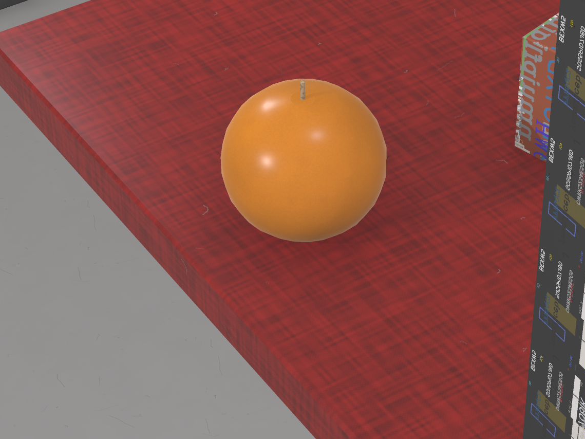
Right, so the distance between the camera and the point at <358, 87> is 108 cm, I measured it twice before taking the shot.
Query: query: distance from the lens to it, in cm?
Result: 108 centimetres.
